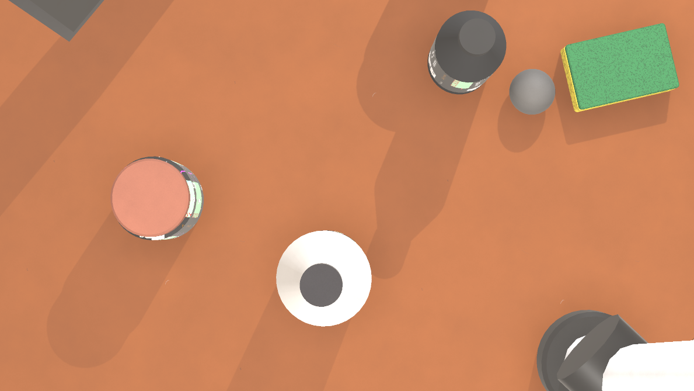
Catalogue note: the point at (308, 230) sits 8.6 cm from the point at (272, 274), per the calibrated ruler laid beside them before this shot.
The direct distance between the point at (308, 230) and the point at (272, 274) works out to 8.6 cm.
